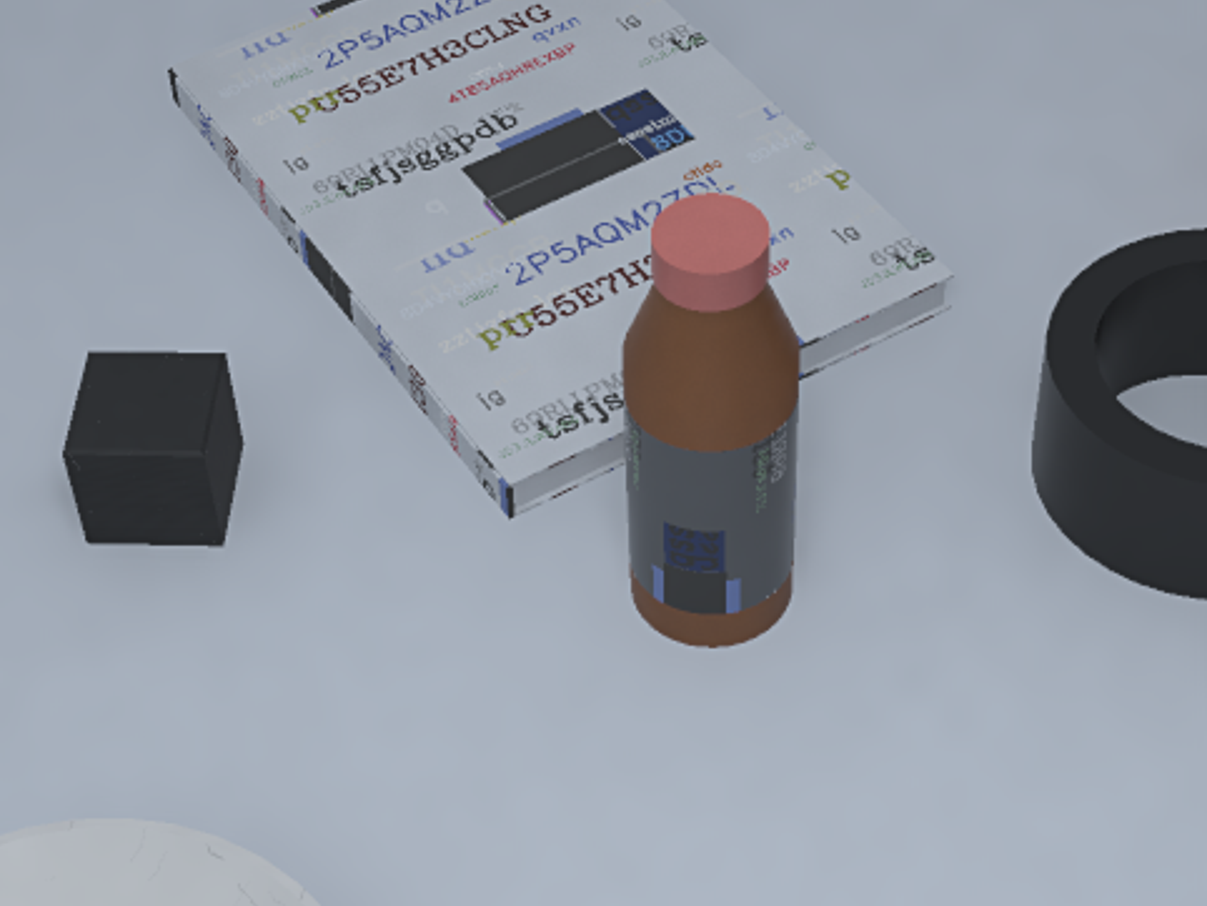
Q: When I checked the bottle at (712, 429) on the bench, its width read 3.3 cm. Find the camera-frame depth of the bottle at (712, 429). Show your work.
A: Actual span ≈ 3.3 cm, as given
Opposite edges: (624, 420), (797, 420)
Span in pixels = 797 - 624 = 173 px
Focal length ≈ 2670 px
Depth = focal length × actual span / span in pixels = 2670 × 3.3 / 173 = 50.9 cm
